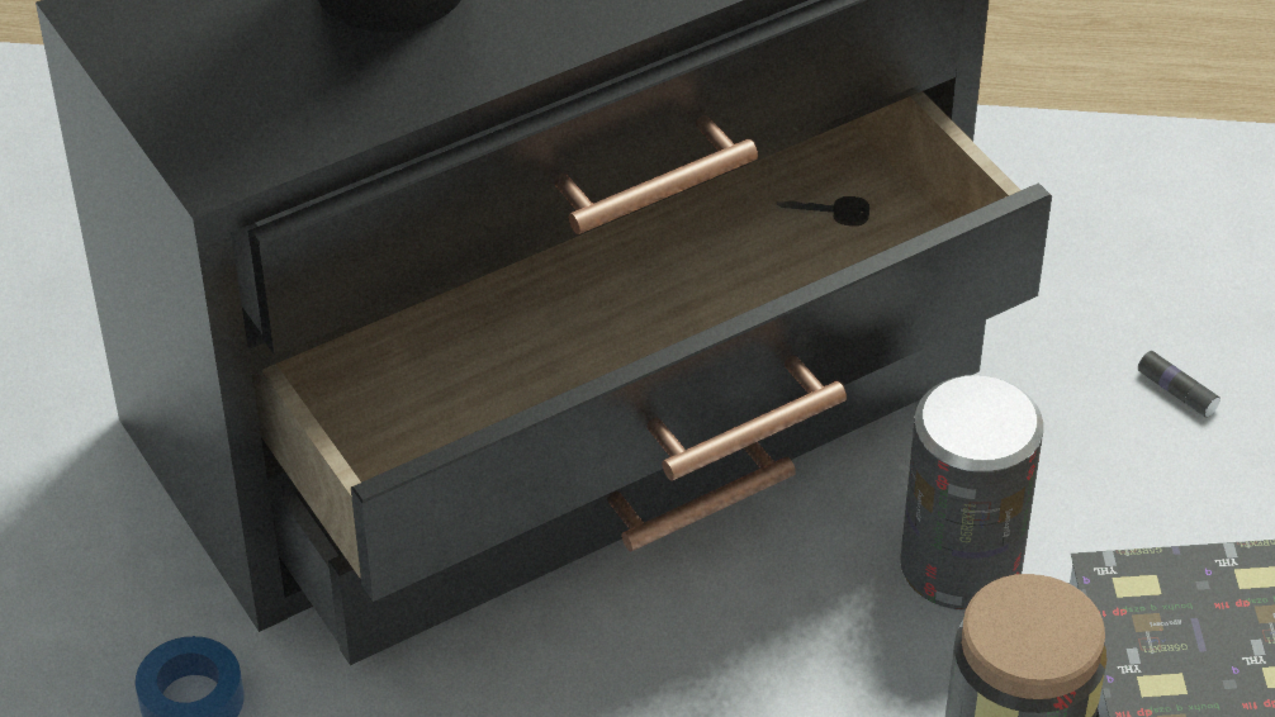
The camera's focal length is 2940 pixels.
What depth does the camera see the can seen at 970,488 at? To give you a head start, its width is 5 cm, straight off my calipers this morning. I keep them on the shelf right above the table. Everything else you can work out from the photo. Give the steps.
Real size = 5.0 cm (your figure)
Edge pixels: (908, 486), (1032, 499)
Apparent size = √((1032 − 908)² + (499 − 486)²) = 125 px
Distance = focal length × real size ÷ apparent size = 2940 × 5.0 ÷ 125 = 117.6 cm
